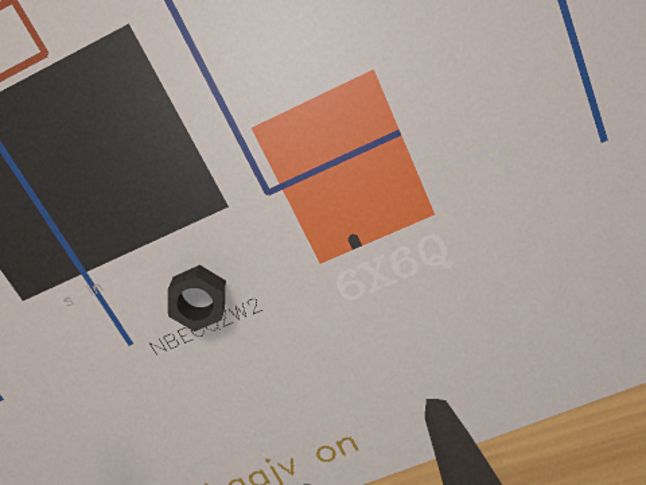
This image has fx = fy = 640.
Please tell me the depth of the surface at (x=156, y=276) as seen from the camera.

19.4 cm

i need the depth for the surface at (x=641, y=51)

17.3 cm

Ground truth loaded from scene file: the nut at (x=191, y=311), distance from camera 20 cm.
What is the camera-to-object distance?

20 cm

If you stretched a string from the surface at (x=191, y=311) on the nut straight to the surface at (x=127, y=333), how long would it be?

2.5 cm

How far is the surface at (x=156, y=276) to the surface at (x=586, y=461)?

16.3 cm

